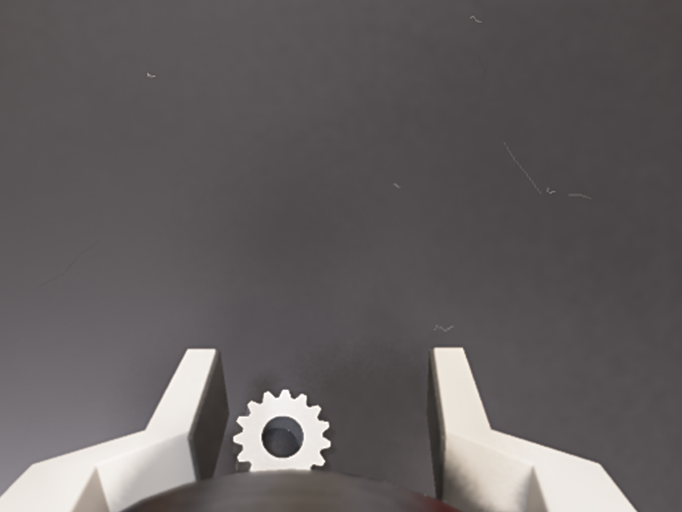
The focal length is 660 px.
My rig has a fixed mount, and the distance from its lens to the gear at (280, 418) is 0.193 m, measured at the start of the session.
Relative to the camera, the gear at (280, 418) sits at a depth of 0.193 m.
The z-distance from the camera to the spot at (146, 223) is 0.228 m.
